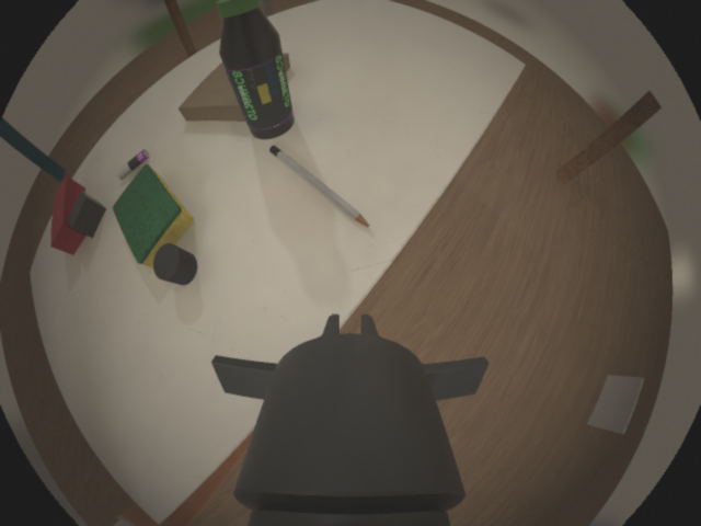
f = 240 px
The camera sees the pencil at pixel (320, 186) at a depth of 18.1 centimeters.
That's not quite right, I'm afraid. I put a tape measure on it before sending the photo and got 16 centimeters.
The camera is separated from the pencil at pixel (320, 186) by 16 centimeters.
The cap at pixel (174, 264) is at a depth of 12.4 centimeters.
